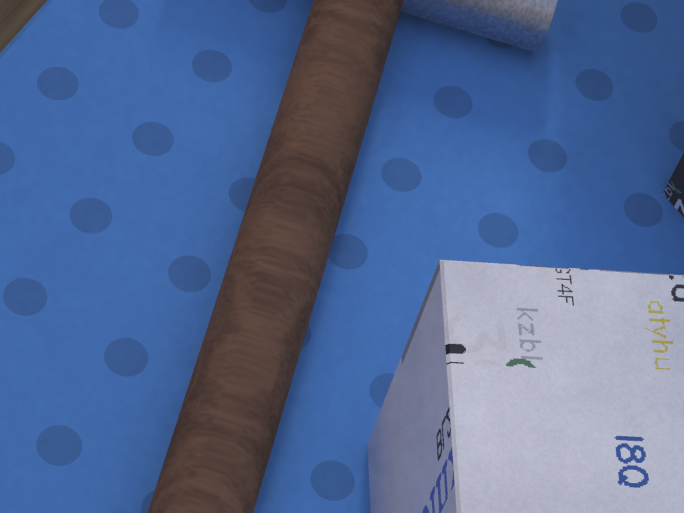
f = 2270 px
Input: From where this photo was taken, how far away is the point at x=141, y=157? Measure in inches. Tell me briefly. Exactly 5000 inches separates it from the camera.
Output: Roughly 24.8 inches. The 5000 inches figure must have the wrong number or unit.
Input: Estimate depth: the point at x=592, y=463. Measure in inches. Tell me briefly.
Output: I'd say 19.5 inches.
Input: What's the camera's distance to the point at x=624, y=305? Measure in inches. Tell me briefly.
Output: Maybe 20.4 inches.
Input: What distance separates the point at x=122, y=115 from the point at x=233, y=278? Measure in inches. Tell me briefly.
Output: Straight line: 2.9 inches.
